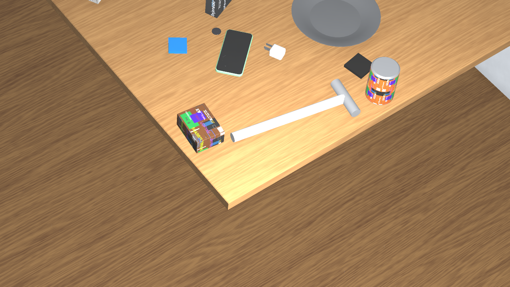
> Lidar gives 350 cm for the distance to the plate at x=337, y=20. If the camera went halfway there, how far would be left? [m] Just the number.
1.75
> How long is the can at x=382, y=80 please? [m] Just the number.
0.12
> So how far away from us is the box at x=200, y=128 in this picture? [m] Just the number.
3.19
